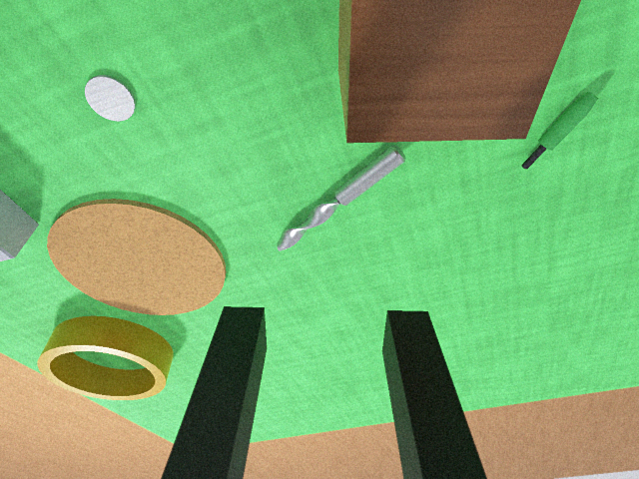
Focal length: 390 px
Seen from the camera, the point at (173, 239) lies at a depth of 9 inches.
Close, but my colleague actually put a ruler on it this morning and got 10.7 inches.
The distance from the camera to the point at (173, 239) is 10.7 inches.
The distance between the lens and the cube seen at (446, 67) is 5.1 inches.
